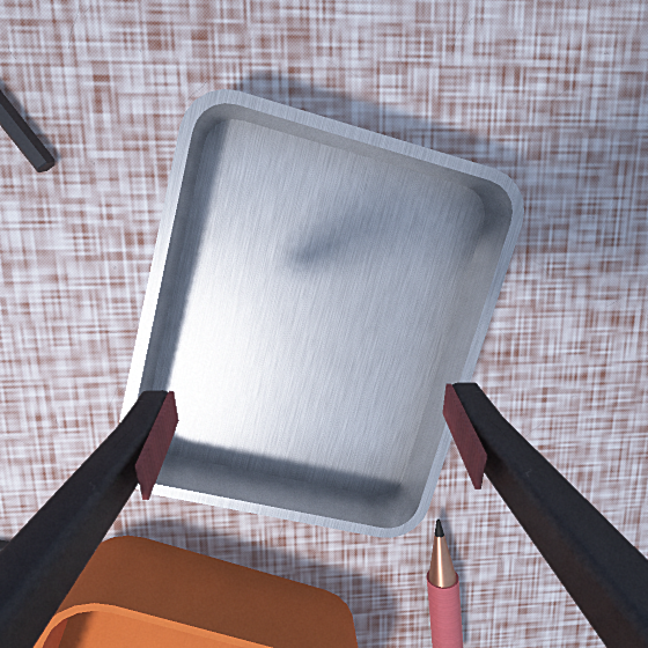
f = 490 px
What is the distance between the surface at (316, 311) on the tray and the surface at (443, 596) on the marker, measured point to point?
I'd say 6.6 inches.
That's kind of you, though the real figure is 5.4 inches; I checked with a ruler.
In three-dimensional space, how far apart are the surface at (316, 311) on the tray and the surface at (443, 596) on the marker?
It comes to 5.4 inches.
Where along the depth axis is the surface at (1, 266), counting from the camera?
The depth is 7.2 inches.
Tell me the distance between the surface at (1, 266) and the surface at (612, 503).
It comes to 11.1 inches.
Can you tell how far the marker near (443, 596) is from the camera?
Depth: 8.4 inches.
